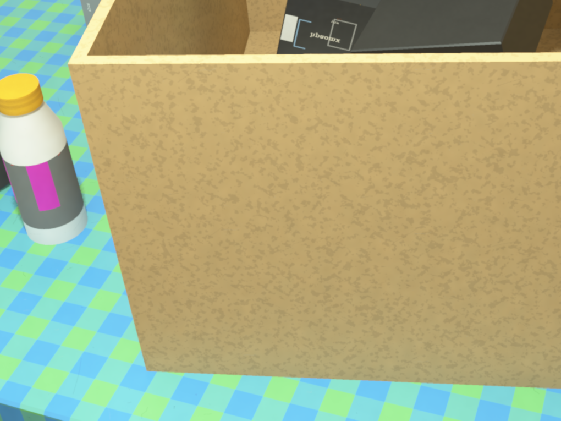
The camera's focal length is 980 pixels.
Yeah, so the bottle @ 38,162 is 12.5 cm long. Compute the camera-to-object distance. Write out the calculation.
Real size = 12.5 cm, as given
Edge pixels: (11, 75), (64, 242)
Size in pixels = sqrt((64 - 11)**2 + (242 - 75)**2) = 175 px
Distance from the camera = focal length * real size / size in pixels = 980 * 12.5 / 175 = 70.0 cm
